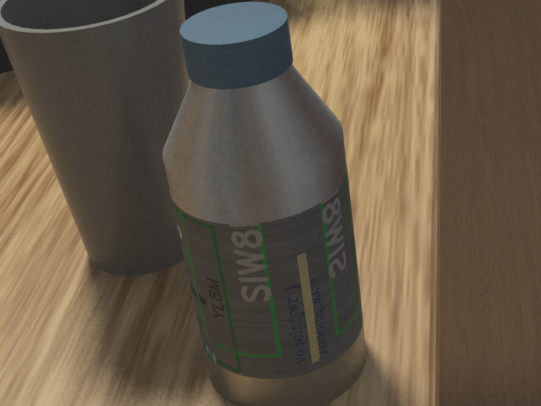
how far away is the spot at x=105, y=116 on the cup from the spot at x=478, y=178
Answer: About 73.3 in.
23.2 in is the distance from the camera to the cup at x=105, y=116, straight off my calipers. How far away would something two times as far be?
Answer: 46.4 in.
